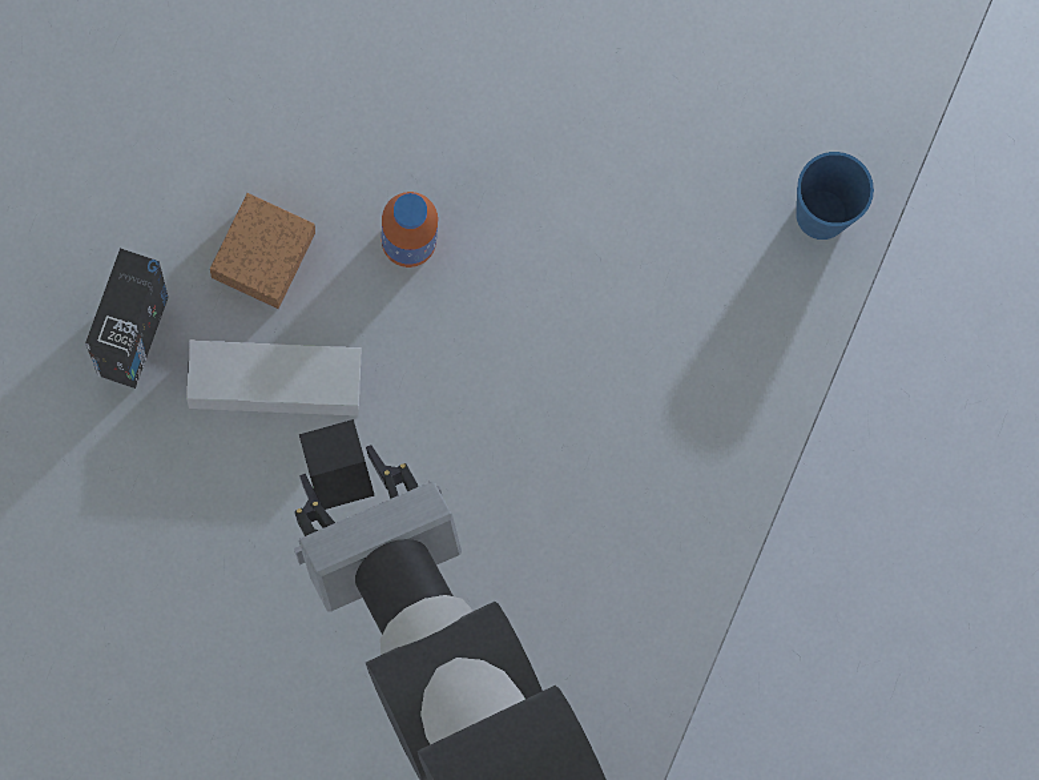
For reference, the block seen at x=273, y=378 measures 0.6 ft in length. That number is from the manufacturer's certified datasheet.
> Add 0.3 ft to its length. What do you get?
0.9 ft
